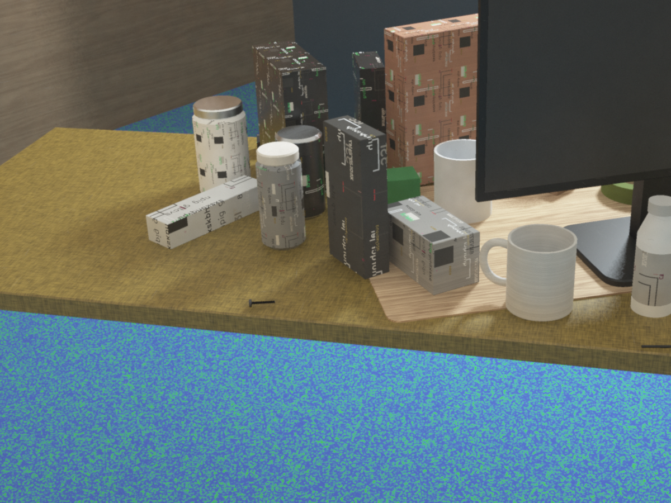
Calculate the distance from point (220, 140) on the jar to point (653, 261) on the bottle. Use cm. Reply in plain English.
A straight line from point (220, 140) on the jar to point (653, 261) on the bottle would be 65.1cm long.
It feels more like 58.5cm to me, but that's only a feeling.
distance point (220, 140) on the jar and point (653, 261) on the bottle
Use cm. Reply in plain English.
The Euclidean distance from point (220, 140) on the jar to point (653, 261) on the bottle measures 65.1cm.
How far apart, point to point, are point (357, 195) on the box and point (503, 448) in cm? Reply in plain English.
A straight line from point (357, 195) on the box to point (503, 448) would be 89.4cm long.
